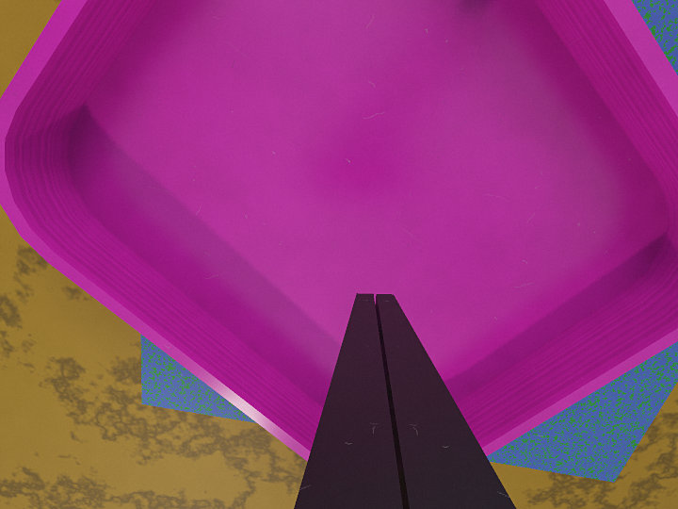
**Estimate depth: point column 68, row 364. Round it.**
0.24 m

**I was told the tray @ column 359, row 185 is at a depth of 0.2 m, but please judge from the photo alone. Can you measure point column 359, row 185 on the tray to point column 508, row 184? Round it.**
0.07 m

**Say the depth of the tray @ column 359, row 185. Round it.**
0.19 m

